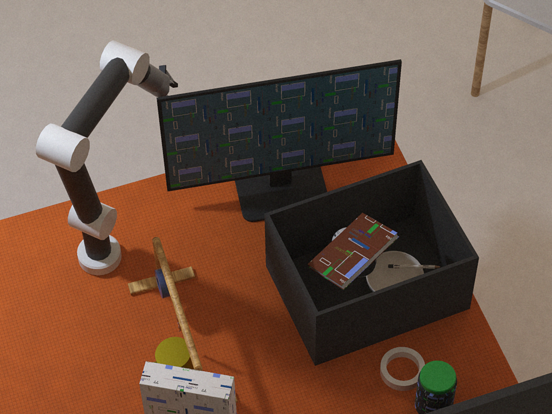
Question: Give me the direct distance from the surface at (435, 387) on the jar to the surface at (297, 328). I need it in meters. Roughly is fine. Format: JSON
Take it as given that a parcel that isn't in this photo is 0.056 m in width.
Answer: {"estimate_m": 0.4}

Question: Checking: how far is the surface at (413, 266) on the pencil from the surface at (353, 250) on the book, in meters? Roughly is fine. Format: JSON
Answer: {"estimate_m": 0.2}

